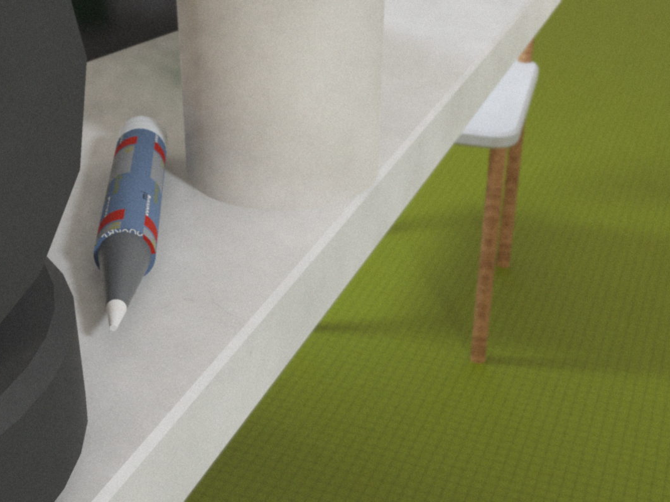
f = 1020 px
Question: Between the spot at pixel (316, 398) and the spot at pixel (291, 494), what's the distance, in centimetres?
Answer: 24.8 centimeters.

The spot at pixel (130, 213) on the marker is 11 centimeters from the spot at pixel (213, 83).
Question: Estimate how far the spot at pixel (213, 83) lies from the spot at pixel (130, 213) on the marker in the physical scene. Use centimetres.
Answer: 11 centimeters.

